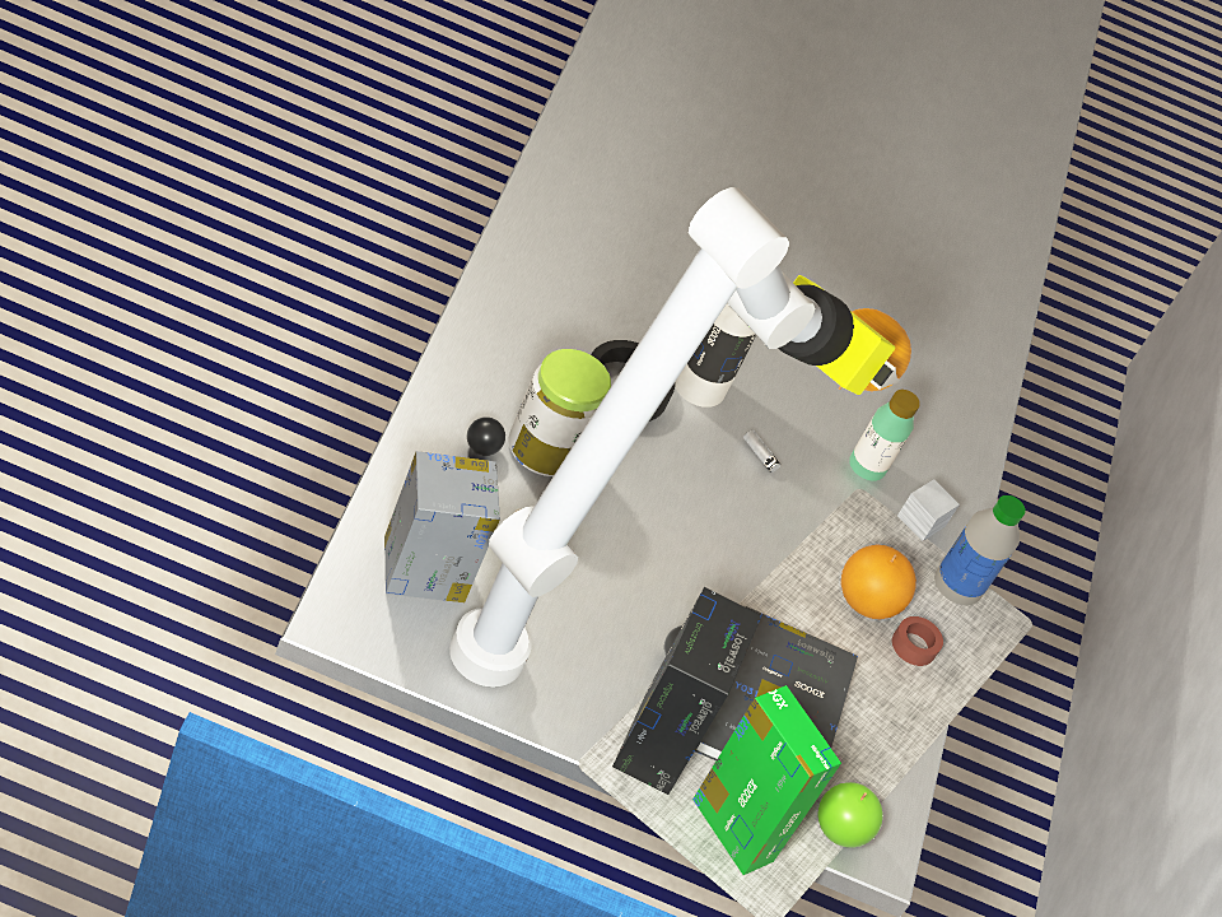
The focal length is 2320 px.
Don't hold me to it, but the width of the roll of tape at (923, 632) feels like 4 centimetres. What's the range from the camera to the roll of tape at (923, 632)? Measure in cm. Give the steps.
True size ~ 4.8 cm
Endpoints: (897, 627), (936, 654)
Size in the image = sqrt((936 - 897)**2 + (654 - 627)**2) = 47 px
Distance from the camera = focal length * true size / size in the image = 2320 * 4.8 / 47 = 236.9 cm
